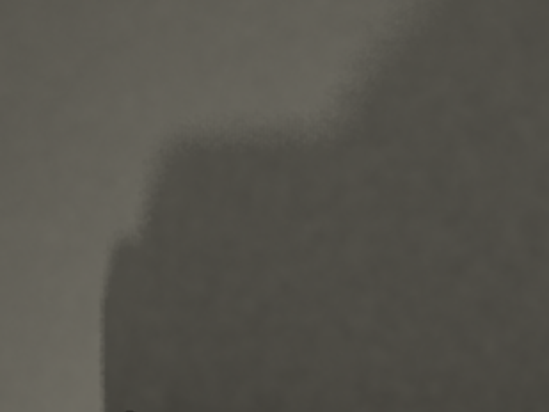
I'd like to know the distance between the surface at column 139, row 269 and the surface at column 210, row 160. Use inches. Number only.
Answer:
1
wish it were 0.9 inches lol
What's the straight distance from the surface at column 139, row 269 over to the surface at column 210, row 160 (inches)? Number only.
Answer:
1
